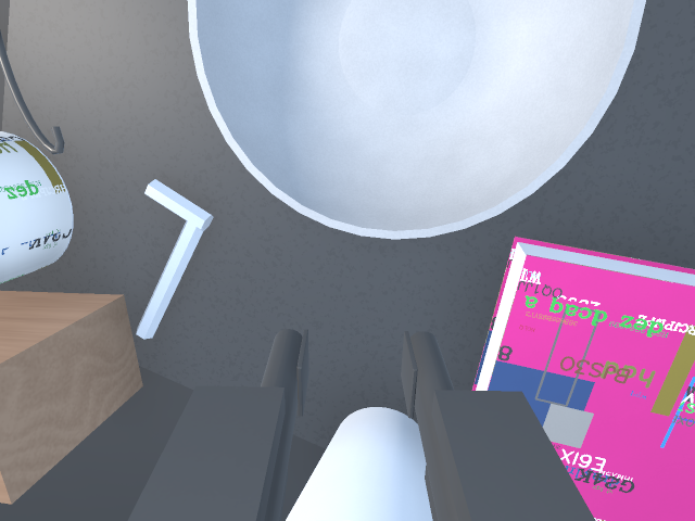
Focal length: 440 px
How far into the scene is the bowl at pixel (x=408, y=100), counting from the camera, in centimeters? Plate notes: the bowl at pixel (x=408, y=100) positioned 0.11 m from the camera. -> 11 centimeters.
